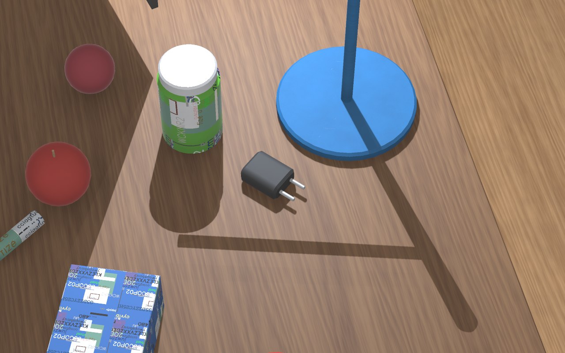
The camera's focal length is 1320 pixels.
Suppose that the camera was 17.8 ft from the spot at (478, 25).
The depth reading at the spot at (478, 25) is 17.8 ft.
